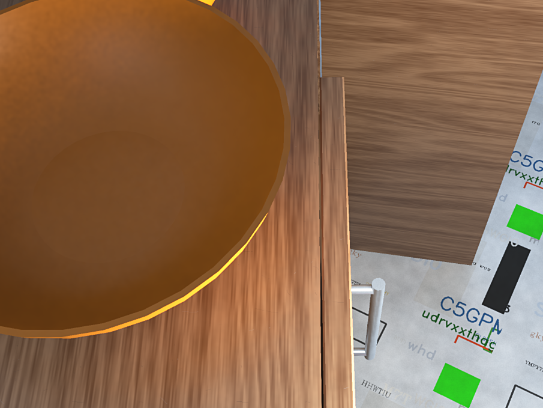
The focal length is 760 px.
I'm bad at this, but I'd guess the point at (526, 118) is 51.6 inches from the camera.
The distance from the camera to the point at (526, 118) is 45.3 inches.
